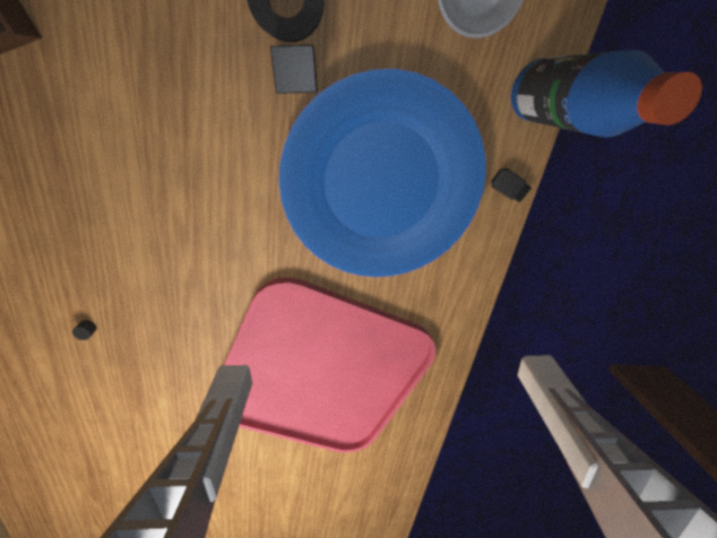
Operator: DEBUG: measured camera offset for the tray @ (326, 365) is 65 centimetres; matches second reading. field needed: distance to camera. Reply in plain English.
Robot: I'll go with the given 65 centimetres.
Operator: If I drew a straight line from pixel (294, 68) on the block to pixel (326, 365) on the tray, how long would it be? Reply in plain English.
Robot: I get 46.7 centimetres.
